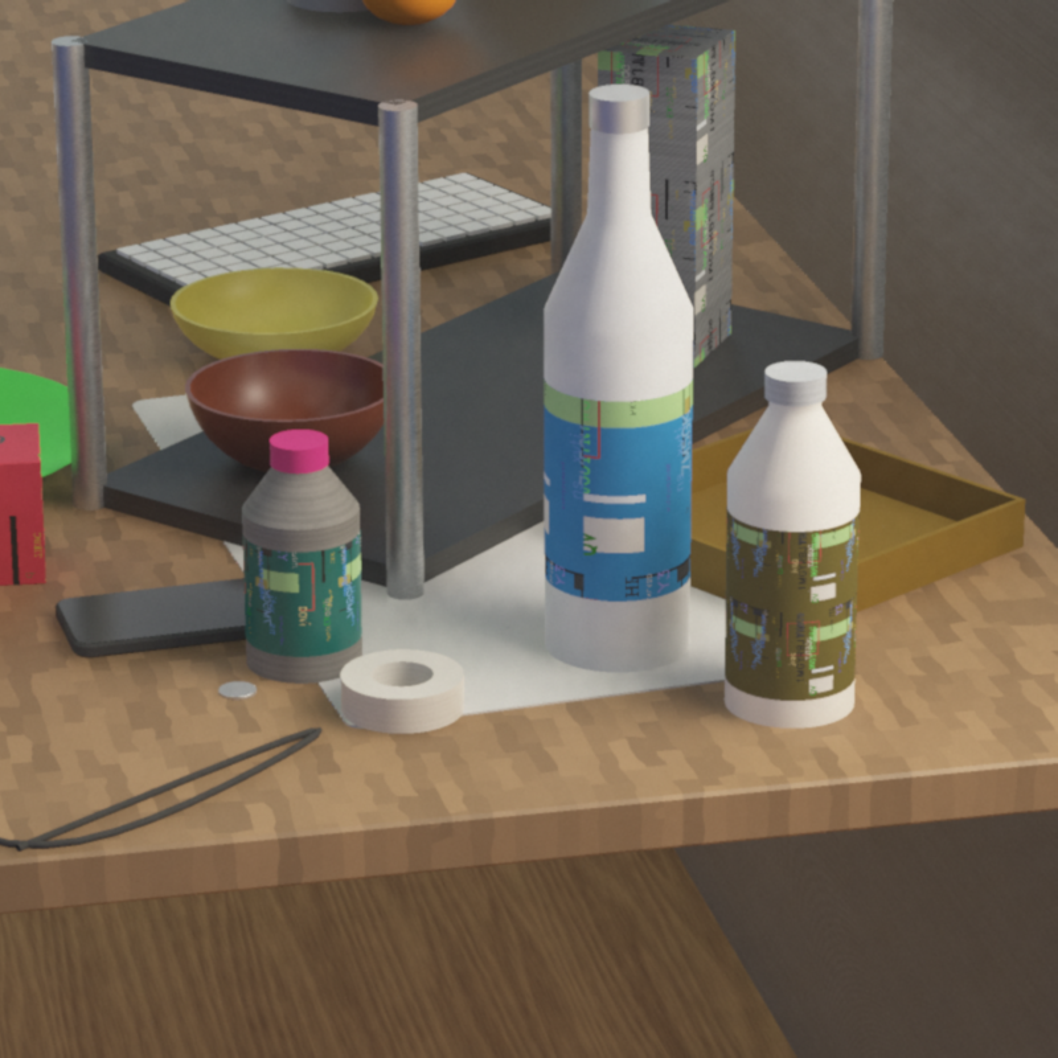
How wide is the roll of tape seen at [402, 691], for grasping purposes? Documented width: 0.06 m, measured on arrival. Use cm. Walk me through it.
Actual span = 6.0 cm (given)
Answer: 6.0 cm
